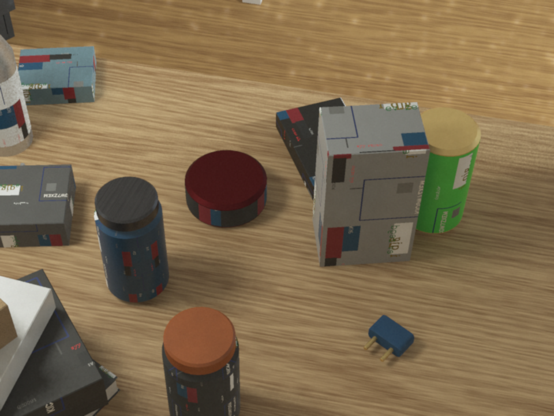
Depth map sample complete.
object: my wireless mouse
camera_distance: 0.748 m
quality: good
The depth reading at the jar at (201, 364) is 0.787 m.
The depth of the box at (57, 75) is 1.145 m.
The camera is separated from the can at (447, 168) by 0.954 m.
